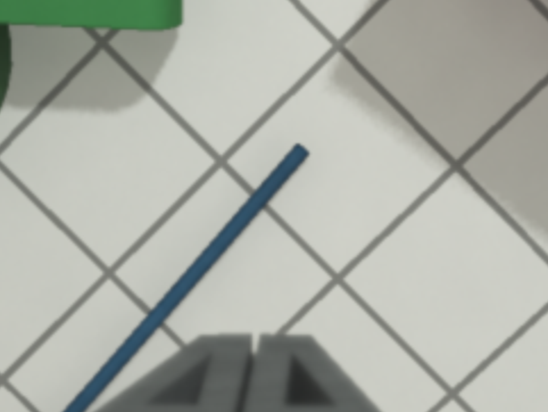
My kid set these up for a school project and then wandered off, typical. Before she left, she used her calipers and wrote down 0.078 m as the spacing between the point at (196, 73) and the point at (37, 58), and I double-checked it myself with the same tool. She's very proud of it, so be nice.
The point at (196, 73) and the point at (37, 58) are 0.078 m apart.
